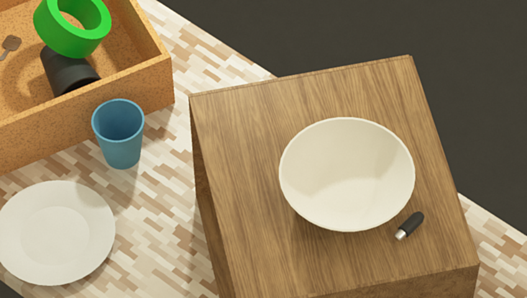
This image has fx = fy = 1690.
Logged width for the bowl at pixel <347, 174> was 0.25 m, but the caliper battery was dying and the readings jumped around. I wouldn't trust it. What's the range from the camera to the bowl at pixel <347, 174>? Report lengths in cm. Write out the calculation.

Real size ~ 17.5 cm
Endpoints: (279, 174), (414, 174)
Size in pixels = 414 - 279 = 135 px
Depth = focal length * real size / size in pixels = 1690 * 17.5 / 135 = 219.1 cm
